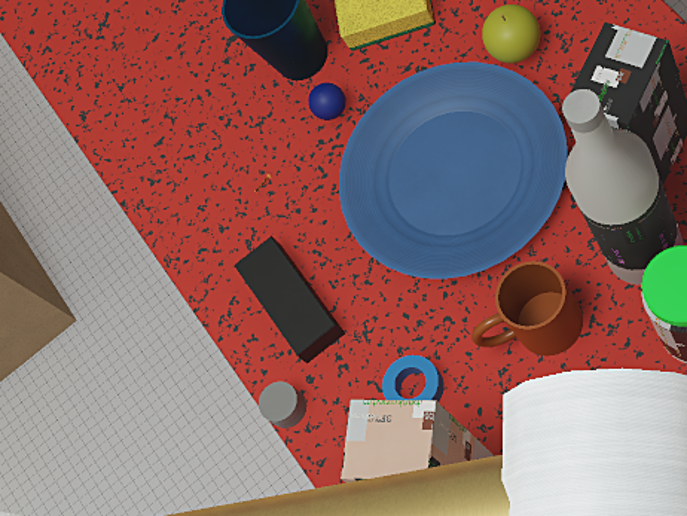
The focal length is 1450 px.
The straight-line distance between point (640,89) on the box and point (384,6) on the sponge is 0.38 meters.
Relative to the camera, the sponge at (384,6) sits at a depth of 1.55 meters.
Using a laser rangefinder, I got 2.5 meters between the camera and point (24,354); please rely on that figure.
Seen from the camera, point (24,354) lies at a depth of 2.5 meters.
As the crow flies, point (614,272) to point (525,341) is 0.12 meters.
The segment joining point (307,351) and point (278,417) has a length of 0.07 meters.
